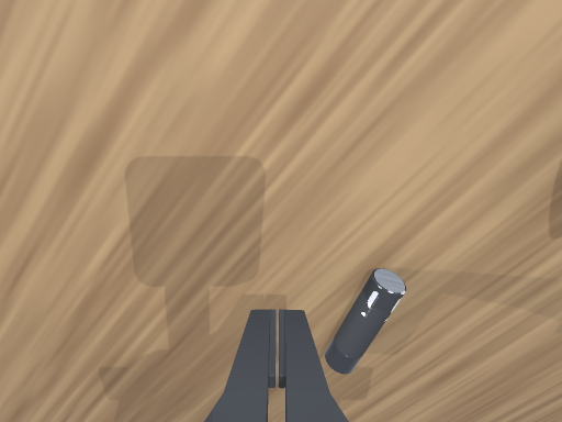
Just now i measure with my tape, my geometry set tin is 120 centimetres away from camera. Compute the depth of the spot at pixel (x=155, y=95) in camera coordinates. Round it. 12 centimetres
